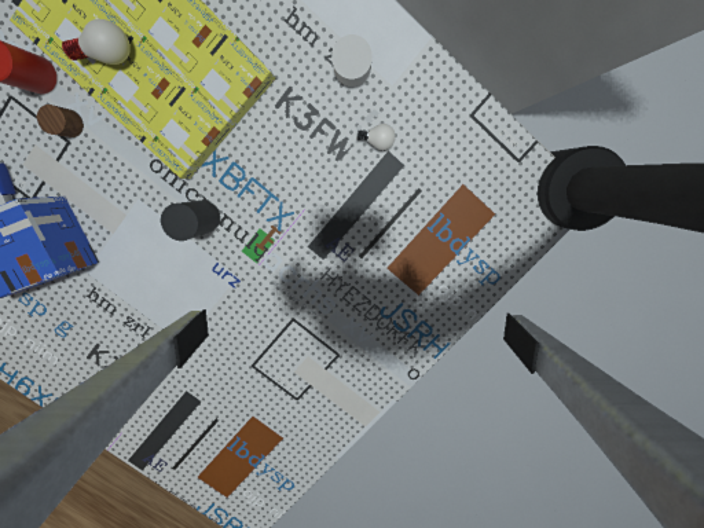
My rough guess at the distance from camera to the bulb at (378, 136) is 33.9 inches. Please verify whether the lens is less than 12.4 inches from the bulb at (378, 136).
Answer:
no
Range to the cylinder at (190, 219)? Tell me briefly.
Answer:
I'd estimate 14.2 inches.
